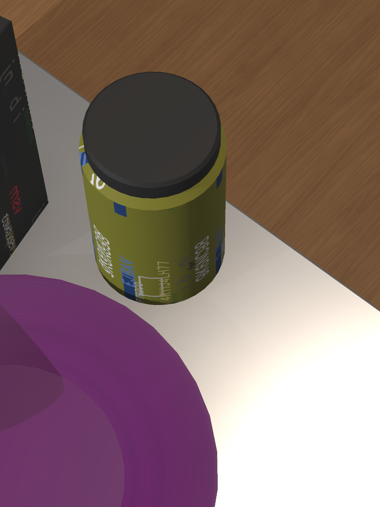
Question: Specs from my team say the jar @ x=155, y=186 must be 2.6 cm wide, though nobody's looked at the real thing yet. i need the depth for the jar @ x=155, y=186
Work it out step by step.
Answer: True span ≈ 8.0 cm
Opposite edges: (84, 188), (225, 188)
Apparent span = 225 − 84 = 141 px
Focal length ≈ 1380 px
Distance from the camera = focal length × true span / apparent span = 1380 × 8.0 / 141 = 78.3 cm
